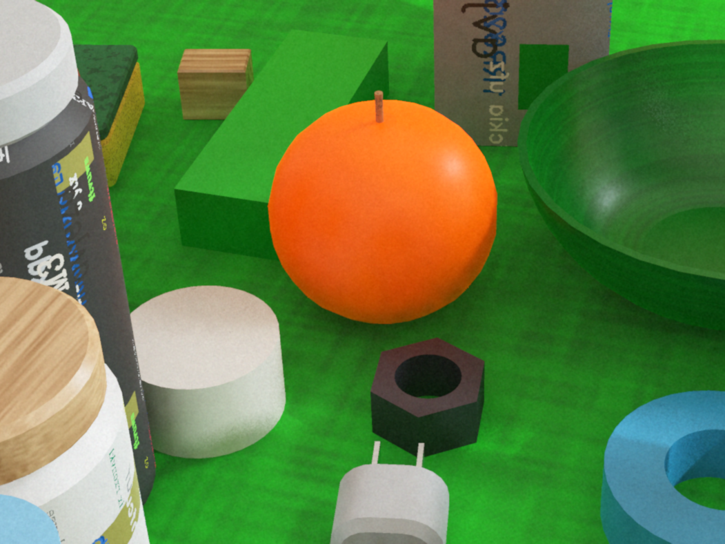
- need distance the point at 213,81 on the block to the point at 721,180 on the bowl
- ~20.2cm
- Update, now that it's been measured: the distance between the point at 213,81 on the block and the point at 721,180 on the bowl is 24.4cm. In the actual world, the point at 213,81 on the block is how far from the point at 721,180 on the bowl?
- 24.4cm
